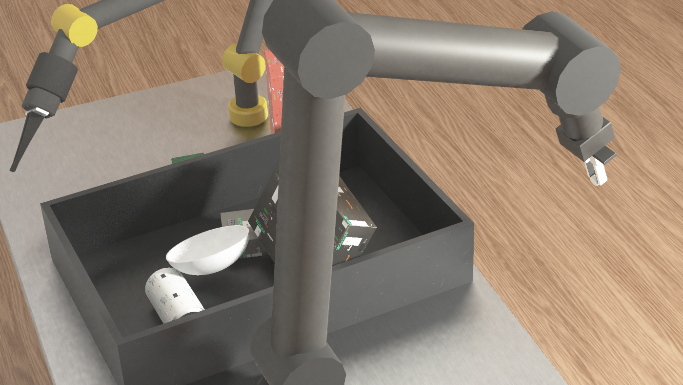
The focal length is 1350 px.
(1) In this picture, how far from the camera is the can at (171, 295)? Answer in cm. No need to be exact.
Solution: ~213 centimeters.
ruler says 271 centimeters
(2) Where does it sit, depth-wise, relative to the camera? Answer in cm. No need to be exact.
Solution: 271 centimeters.
